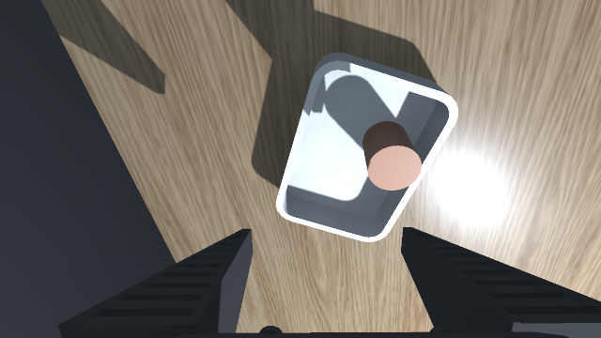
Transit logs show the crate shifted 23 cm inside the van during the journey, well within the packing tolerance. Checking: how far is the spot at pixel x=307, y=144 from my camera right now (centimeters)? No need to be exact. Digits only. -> 17
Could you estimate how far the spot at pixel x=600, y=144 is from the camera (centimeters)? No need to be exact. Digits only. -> 16
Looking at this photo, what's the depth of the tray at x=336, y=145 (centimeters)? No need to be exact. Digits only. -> 17
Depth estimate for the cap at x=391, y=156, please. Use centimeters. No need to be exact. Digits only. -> 14
